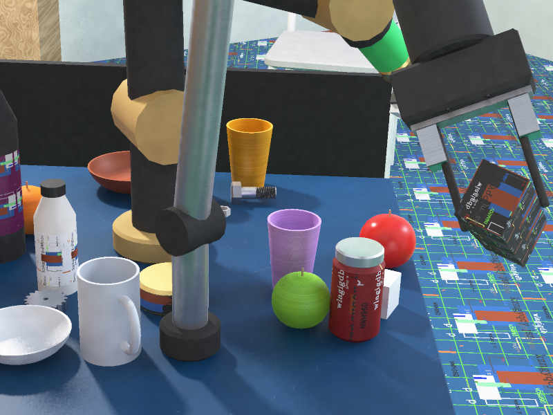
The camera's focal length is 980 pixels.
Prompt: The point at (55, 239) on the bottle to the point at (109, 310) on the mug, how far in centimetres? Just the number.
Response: 17.8

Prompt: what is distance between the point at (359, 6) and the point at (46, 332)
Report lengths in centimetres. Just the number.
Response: 54.6

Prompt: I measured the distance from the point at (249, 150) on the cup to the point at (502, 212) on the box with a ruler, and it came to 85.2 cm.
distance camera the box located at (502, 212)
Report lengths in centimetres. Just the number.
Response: 70.5

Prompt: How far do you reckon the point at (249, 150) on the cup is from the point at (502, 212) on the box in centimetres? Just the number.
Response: 85.2

